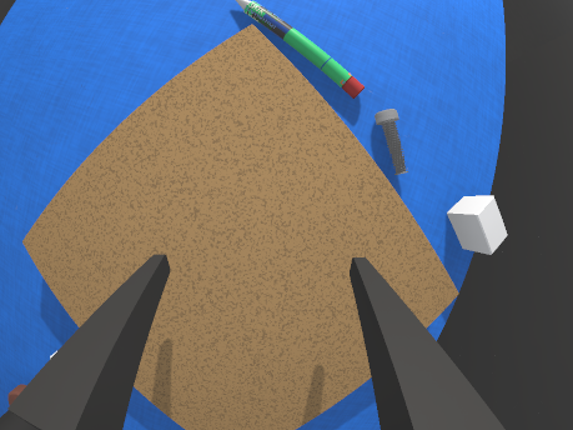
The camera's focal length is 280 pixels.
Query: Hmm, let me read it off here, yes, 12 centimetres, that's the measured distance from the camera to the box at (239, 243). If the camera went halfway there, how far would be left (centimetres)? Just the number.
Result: 6
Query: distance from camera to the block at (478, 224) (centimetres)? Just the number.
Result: 13
